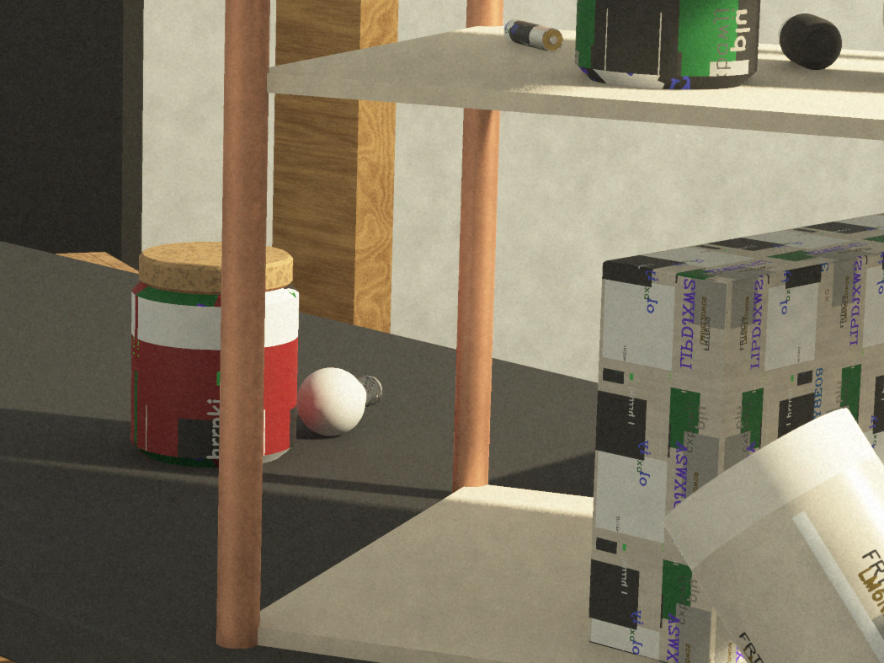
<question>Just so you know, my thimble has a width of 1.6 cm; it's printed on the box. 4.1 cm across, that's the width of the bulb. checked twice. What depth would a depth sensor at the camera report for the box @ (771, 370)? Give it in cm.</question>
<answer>Around 131 cm.</answer>
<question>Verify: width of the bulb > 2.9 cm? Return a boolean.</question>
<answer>True</answer>
